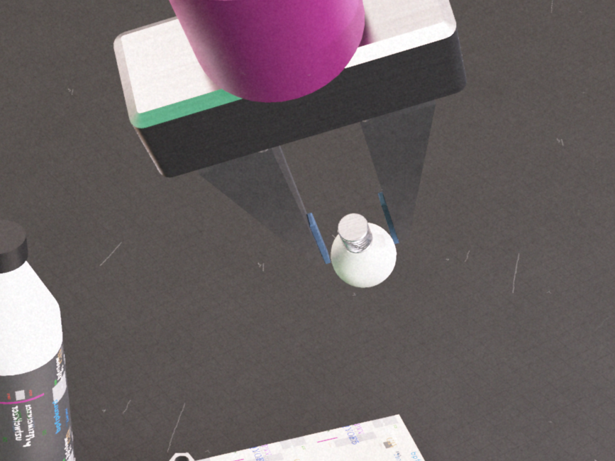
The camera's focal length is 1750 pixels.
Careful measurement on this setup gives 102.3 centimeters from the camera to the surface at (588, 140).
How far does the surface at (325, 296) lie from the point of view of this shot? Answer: The depth is 90.6 centimeters.
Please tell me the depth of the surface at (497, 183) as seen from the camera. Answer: 98.8 centimeters from the camera.
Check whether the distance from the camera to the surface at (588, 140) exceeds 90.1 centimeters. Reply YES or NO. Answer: YES
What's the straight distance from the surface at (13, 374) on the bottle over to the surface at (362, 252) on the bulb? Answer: Straight line: 26 centimeters.
